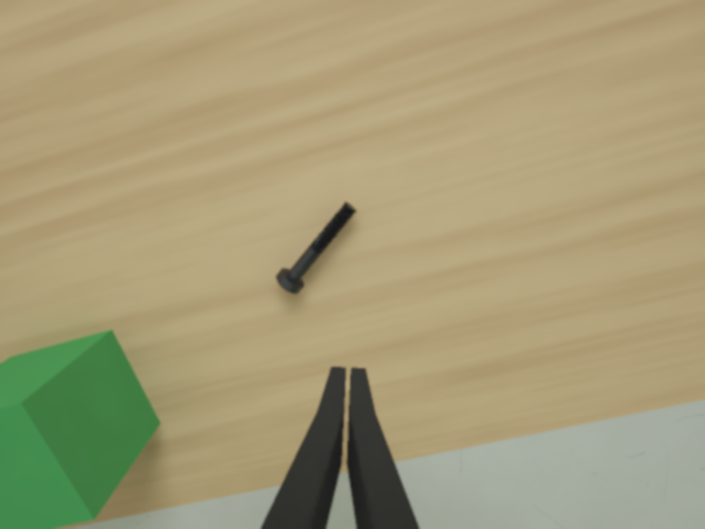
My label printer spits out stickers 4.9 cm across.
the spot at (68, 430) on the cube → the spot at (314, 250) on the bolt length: 9 cm
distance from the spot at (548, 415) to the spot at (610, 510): 6 cm
